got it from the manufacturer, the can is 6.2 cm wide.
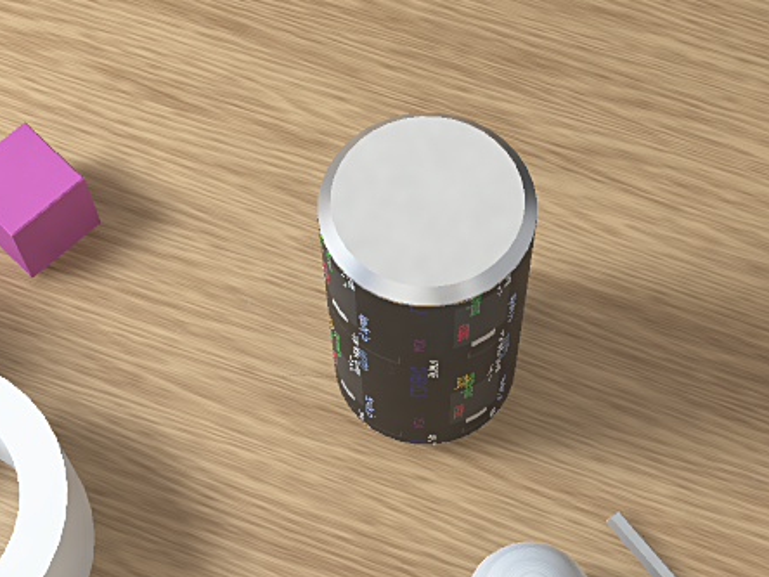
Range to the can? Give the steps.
Physical size = 6.2 cm (as stated)
Endpoints: (324, 278), (527, 278)
Size in the image = 527 − 324 = 203 px
Focal length ≈ 1610 px
Distance from the camera = focal length × physical size ÷ size in the image = 1610 × 6.2 ÷ 203 = 49.2 cm
